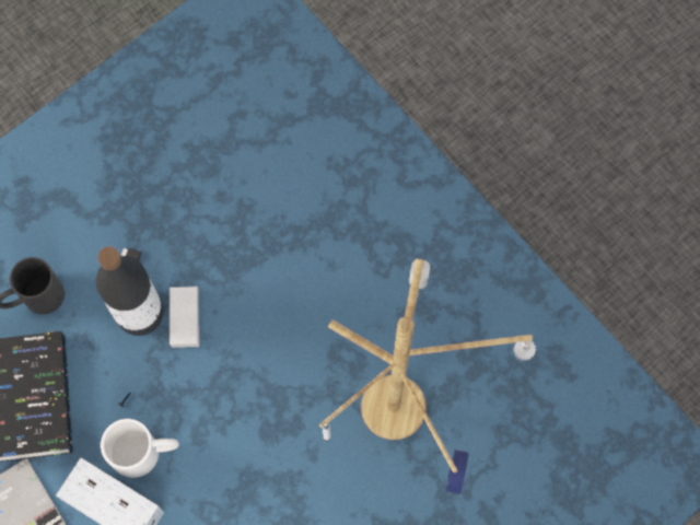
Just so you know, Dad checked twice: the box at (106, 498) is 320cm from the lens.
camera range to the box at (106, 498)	320cm.
